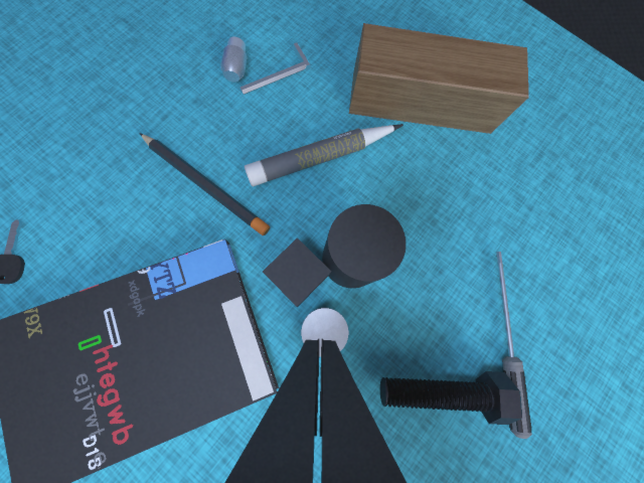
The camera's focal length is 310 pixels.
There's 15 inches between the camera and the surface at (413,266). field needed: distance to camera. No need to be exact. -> Depth: 15 inches.
